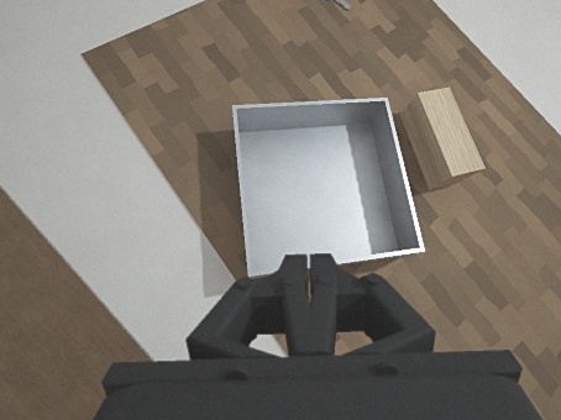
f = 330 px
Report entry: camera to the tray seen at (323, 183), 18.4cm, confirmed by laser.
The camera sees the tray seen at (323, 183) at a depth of 18.4cm.
